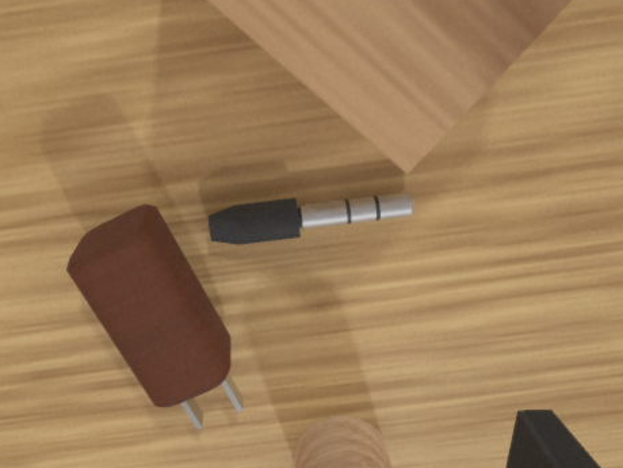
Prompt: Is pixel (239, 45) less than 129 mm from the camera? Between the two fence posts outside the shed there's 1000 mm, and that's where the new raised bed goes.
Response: No.

